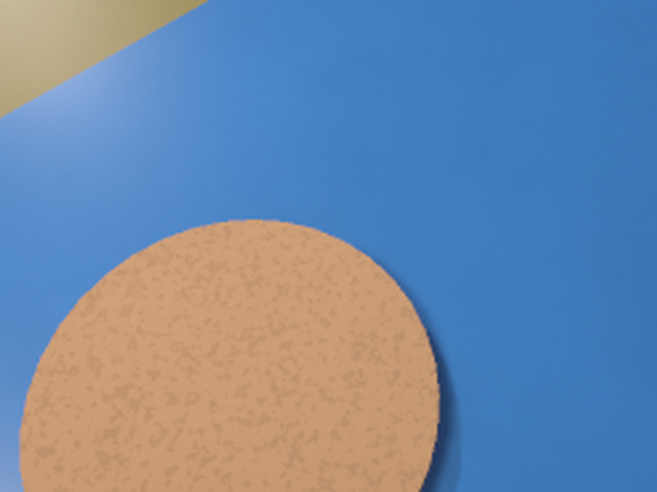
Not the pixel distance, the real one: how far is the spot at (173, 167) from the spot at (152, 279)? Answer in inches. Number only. 1.4
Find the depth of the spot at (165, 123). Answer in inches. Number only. 7.9
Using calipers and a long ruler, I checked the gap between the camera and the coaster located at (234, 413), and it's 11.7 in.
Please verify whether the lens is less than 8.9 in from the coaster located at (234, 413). No.
